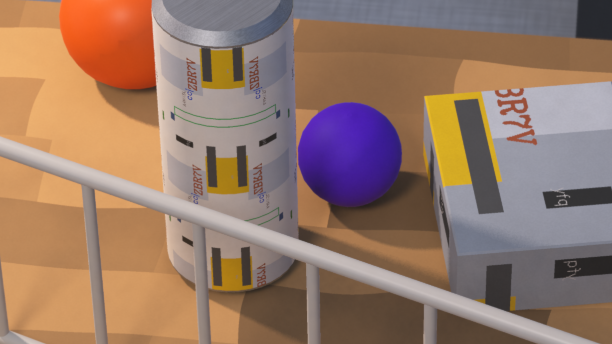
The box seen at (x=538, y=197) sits 1113 millimetres from the camera.
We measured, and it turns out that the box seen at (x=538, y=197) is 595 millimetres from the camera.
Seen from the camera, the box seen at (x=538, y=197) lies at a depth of 595 millimetres.
